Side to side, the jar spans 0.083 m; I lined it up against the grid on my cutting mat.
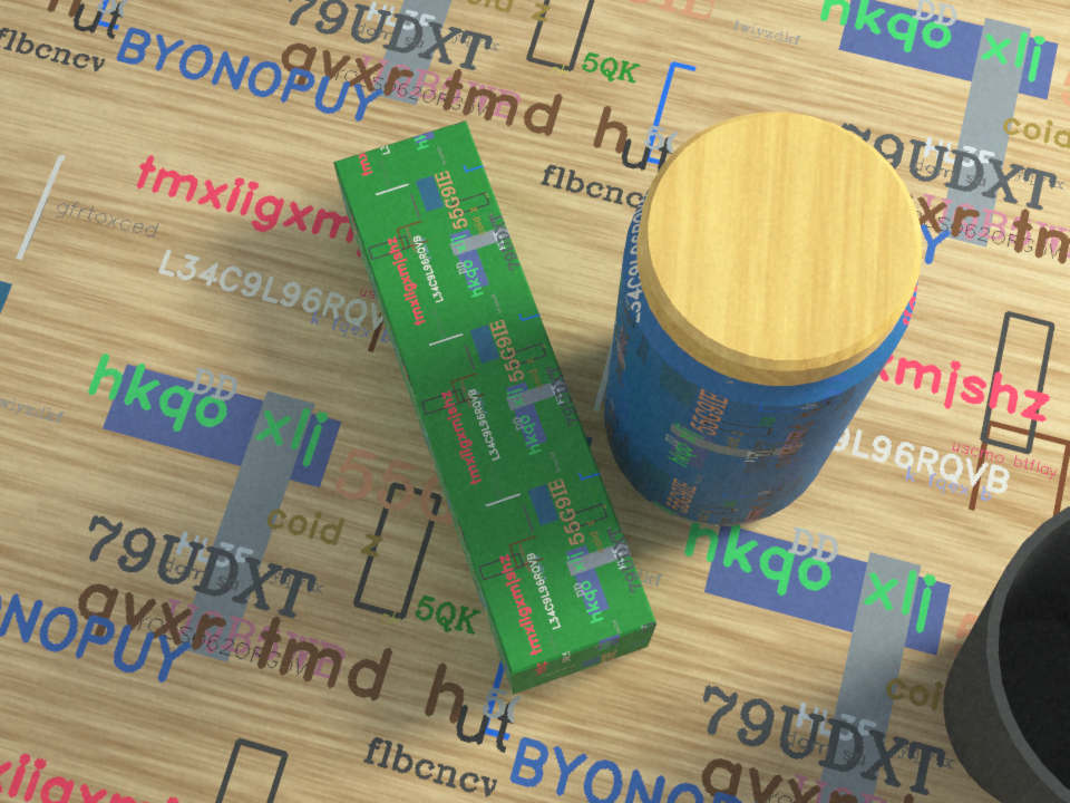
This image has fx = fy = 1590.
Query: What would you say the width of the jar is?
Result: 0.083 m wide.
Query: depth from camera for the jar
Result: That's 0.436 m.
